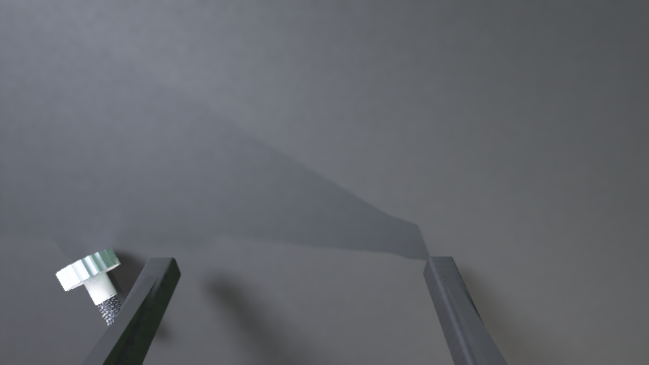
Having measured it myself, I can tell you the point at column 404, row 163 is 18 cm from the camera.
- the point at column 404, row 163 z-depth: 18 cm
